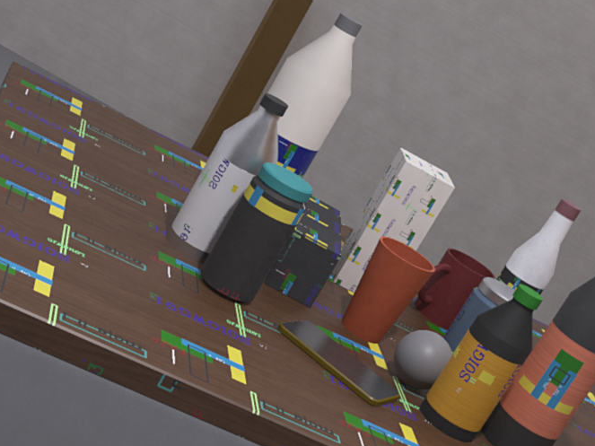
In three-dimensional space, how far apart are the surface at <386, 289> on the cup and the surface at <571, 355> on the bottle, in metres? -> 0.229
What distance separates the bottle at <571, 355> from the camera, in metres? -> 1.339
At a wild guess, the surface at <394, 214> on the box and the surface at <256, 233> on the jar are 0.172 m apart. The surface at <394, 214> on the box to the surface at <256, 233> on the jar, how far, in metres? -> 0.311
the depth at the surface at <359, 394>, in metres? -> 1.301
